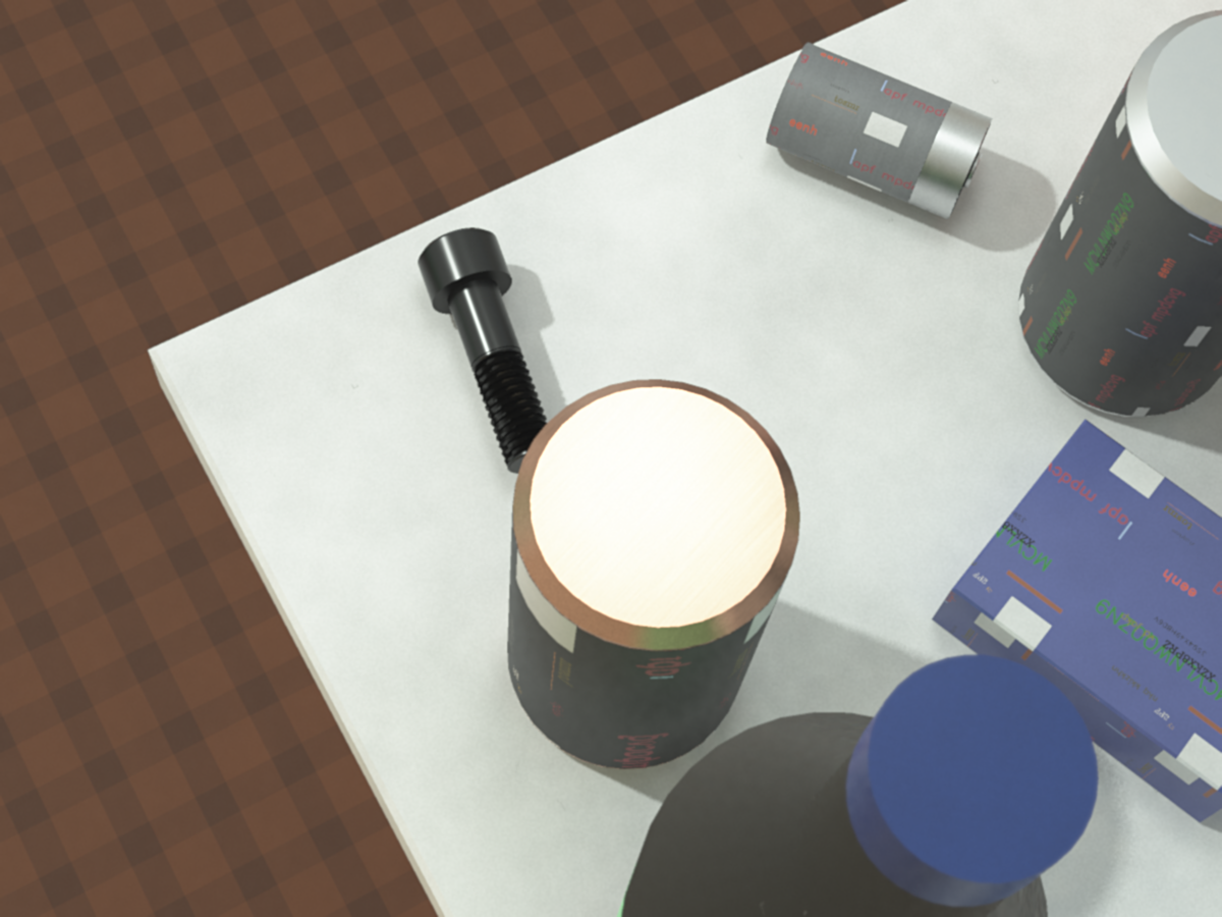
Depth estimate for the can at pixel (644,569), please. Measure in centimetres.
I'd estimate 46.3 centimeters.
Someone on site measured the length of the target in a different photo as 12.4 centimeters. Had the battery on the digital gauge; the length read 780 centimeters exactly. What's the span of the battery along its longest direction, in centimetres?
It looks closer to 6.2 centimeters, so I'd double-check that 780 centimeters.
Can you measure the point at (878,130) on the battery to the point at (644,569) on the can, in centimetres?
~20.8 centimeters
